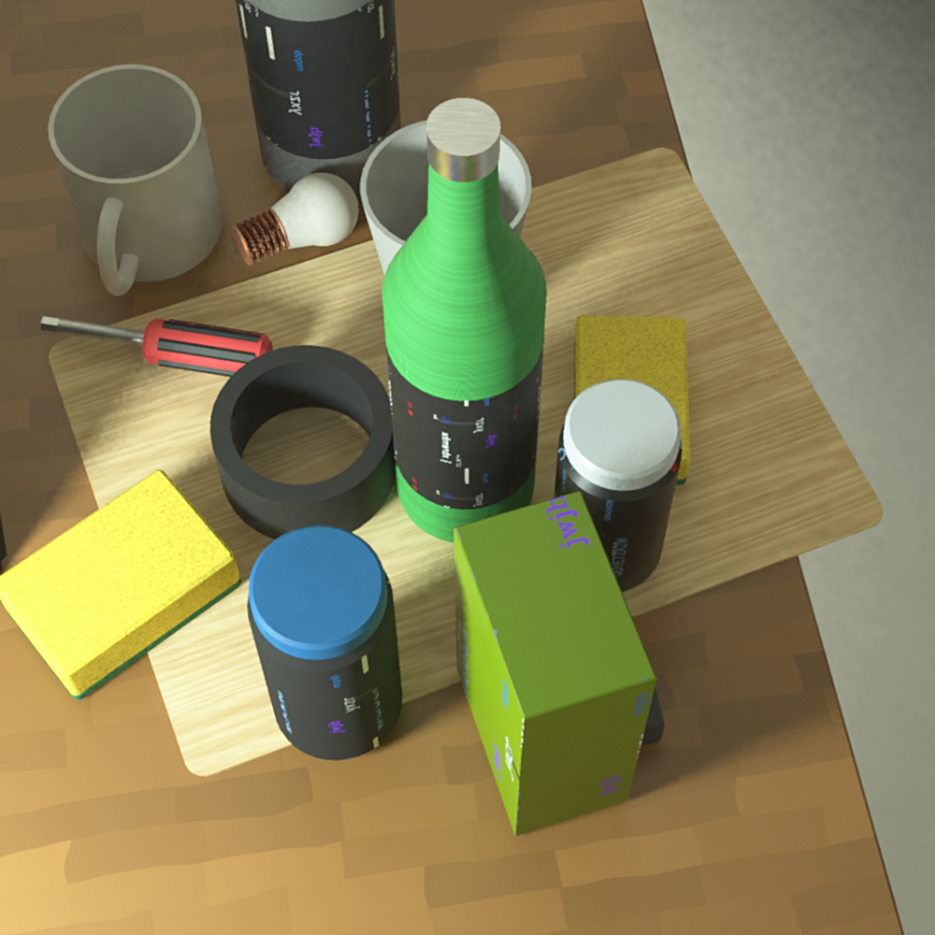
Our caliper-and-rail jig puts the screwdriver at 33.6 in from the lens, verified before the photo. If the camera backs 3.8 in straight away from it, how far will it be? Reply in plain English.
Going by the figure you gave, it's 37.4 in.

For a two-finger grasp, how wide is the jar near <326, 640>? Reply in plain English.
2.2 in wide.

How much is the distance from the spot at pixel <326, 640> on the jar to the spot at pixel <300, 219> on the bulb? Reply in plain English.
I get 11.3 in.

